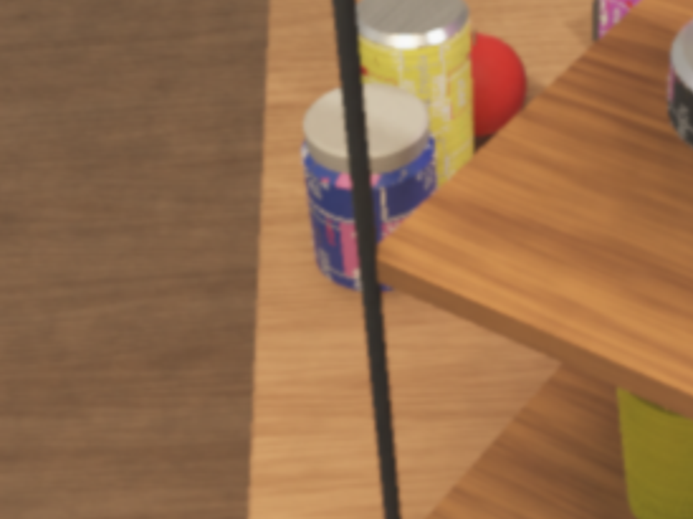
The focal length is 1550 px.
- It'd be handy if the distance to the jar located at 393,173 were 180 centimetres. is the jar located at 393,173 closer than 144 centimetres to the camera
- Yes.
